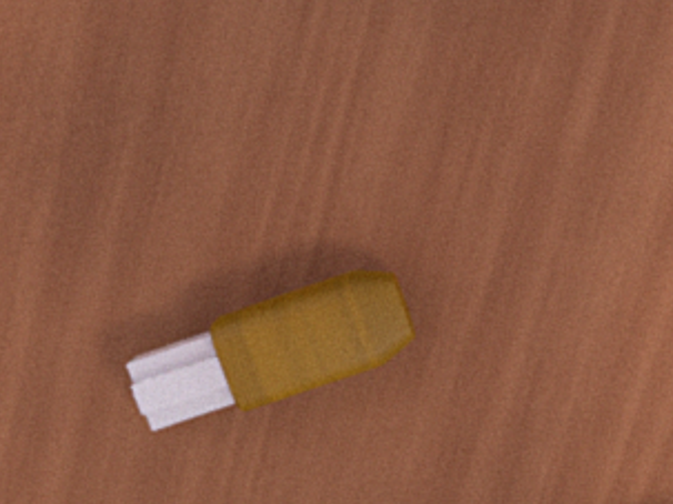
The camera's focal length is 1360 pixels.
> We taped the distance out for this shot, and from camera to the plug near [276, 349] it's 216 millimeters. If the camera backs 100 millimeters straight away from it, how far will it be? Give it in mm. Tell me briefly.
Going by the figure you gave, it's 316 millimeters.
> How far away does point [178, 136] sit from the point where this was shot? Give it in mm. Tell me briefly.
The camera is 228 millimeters from point [178, 136].
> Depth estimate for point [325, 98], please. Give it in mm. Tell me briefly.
The depth is 225 millimeters.
